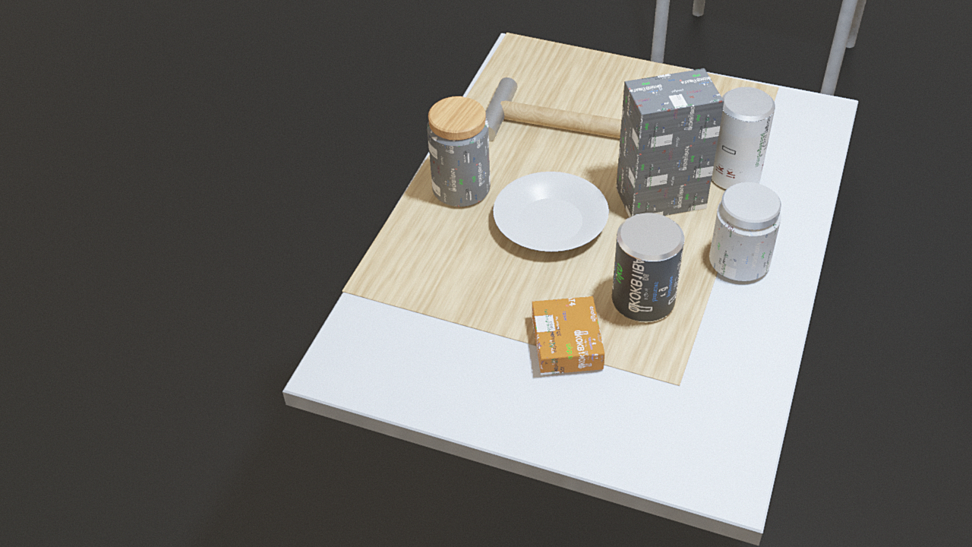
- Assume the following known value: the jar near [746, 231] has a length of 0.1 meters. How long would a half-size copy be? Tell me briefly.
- Going by the figure you gave, it's 0.05 meters.
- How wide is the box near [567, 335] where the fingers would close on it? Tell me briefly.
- 0.06 meters
